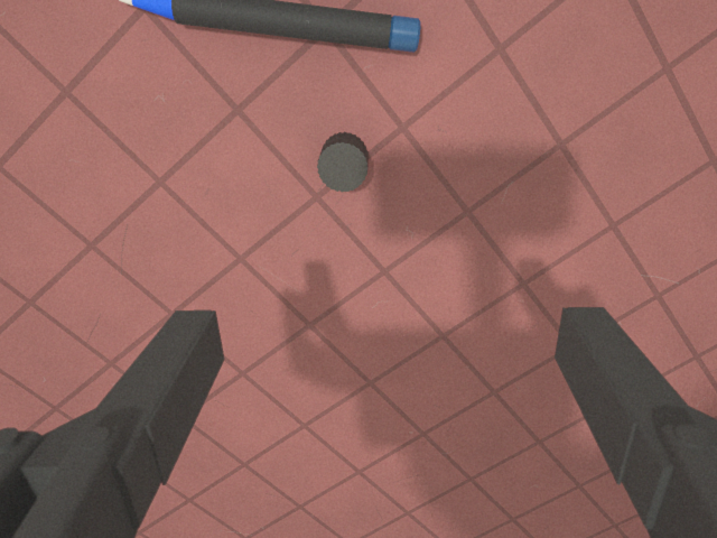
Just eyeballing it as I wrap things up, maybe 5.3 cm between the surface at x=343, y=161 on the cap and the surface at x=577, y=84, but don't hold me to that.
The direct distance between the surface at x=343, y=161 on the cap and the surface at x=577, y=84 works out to 11 cm.
